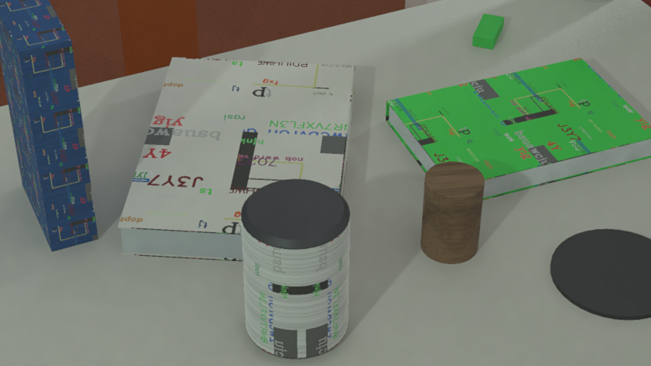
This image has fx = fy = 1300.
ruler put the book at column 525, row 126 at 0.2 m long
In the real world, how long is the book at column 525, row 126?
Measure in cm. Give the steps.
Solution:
Real span = 20.0 cm (your figure)
No estimate is needed, so the answer is 20.0 cm.
